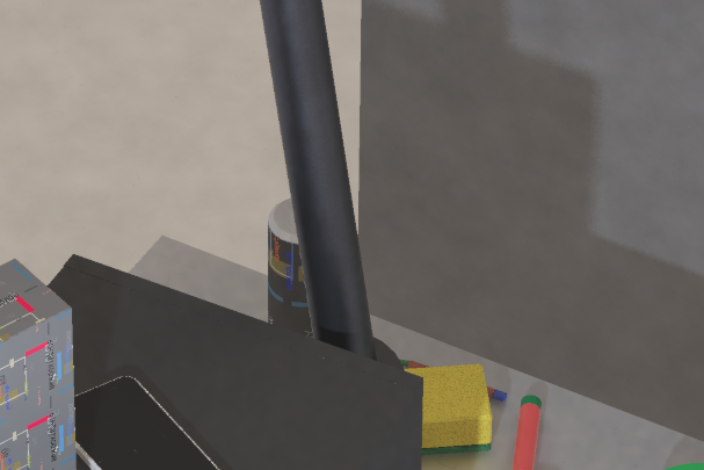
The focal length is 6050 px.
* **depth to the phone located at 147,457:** 13 feet
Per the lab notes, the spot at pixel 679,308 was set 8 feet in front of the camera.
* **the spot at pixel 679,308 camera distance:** 8 feet
